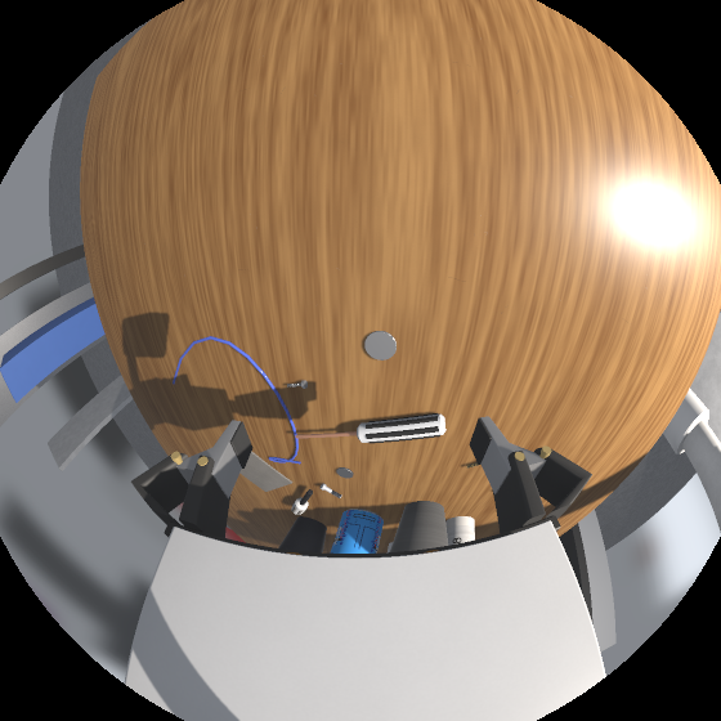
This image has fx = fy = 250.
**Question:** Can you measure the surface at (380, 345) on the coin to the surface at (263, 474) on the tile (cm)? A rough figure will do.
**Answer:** The distance is about 29 cm.

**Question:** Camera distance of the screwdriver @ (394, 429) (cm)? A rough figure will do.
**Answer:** The screwdriver @ (394, 429) sits about 20 cm away.

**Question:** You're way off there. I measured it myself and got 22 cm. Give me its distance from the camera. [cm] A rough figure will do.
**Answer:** 22 cm.

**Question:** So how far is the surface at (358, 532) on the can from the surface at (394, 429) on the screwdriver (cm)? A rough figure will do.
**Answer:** It comes to 22 cm.

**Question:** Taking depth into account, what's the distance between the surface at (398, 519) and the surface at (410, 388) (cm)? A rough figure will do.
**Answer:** 28 cm

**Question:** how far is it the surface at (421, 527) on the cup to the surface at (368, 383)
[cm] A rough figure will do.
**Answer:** I get 21 cm.

